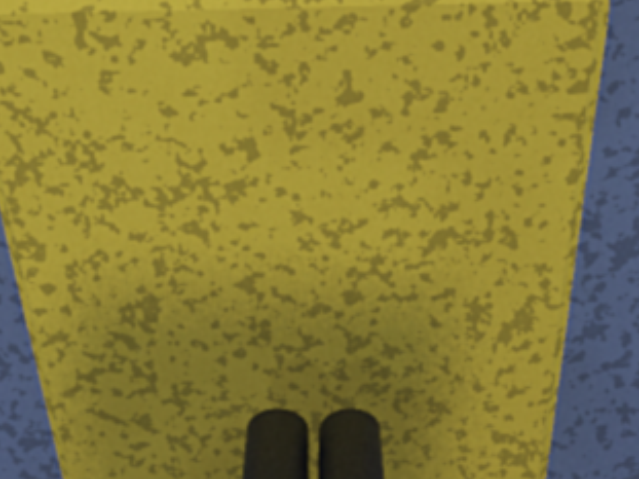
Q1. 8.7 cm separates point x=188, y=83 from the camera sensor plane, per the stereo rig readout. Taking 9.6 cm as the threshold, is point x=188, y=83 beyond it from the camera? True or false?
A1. False

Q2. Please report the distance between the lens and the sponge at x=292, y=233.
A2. ~9.7 cm

